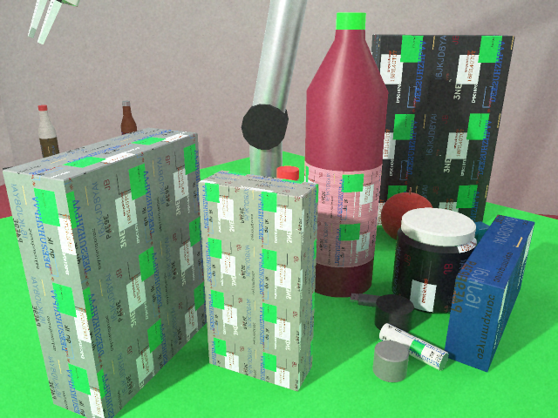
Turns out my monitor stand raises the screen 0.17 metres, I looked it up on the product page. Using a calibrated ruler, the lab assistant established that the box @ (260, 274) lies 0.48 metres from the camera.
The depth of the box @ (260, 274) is 0.48 metres.
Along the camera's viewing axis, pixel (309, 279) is 0.49 metres out.
